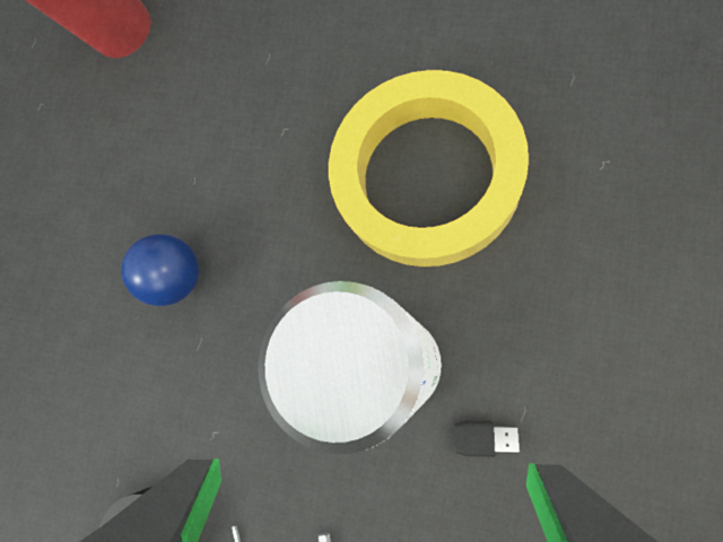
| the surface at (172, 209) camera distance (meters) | 0.326 |
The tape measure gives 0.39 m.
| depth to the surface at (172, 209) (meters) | 0.39 |
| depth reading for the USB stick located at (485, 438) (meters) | 0.305 |
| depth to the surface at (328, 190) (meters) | 0.367 |
